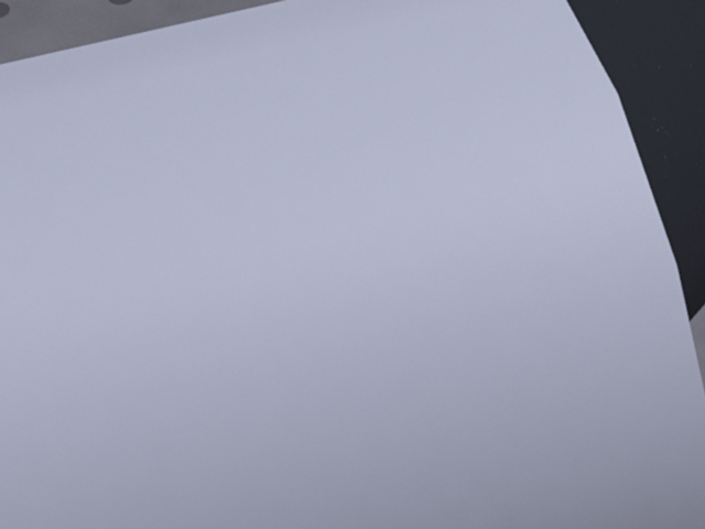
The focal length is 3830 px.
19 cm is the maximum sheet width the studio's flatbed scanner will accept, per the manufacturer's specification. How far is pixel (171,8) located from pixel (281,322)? Looks like 110.4 cm.
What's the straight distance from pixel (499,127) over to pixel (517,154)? Roughly 0.4 cm in a straight line.
